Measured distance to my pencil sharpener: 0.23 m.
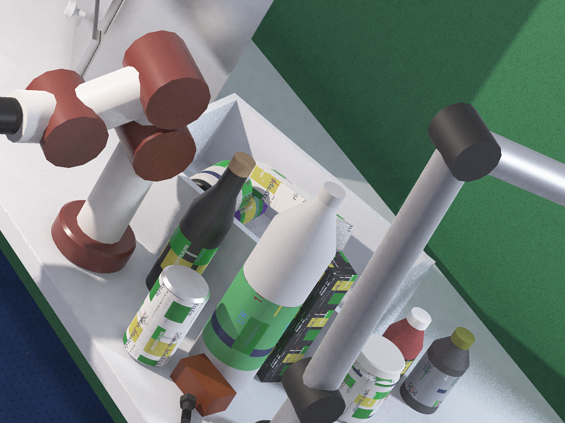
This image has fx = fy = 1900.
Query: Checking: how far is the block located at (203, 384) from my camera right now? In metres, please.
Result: Approx. 2.33 m.
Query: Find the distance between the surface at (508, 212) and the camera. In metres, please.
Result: Approx. 2.87 m.
